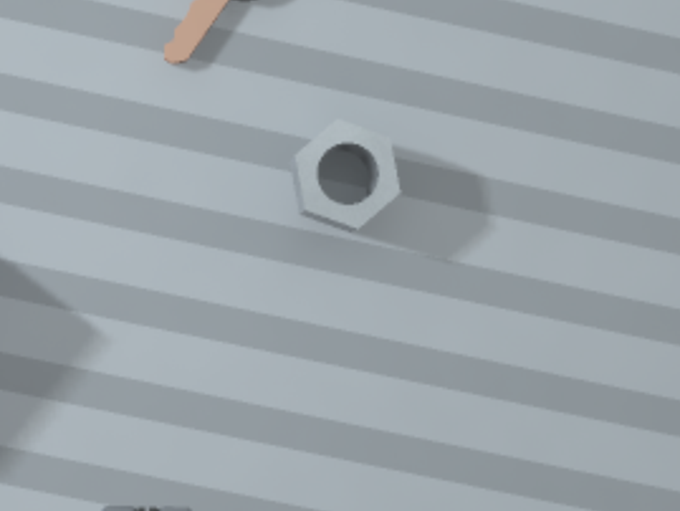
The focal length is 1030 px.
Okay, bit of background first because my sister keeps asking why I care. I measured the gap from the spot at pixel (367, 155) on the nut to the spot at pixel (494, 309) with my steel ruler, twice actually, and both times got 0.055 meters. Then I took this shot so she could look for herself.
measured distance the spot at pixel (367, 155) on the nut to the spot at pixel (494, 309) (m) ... 0.055
